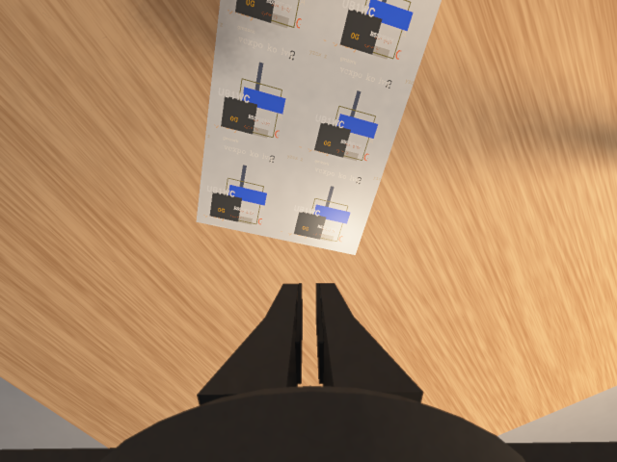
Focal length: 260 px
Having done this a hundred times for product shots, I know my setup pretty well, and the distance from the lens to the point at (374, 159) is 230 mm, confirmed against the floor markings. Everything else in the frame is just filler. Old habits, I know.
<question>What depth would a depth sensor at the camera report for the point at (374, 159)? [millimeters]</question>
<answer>230 mm</answer>
